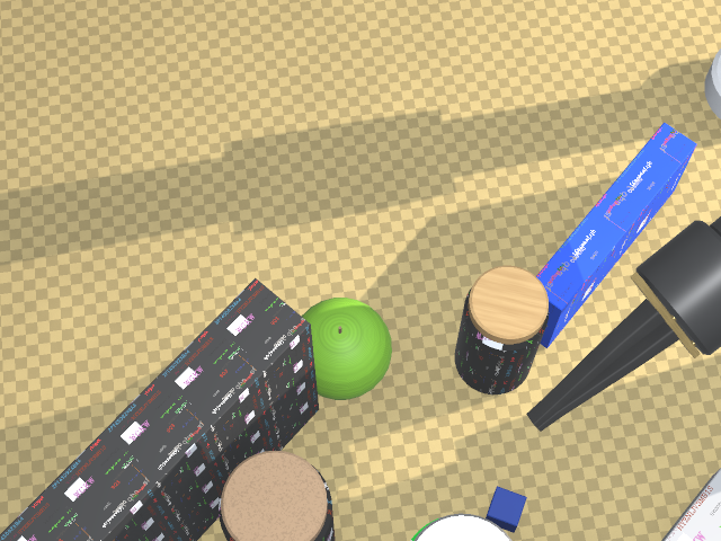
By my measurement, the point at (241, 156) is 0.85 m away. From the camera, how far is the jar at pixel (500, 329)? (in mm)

696 mm

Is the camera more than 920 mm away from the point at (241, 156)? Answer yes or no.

no

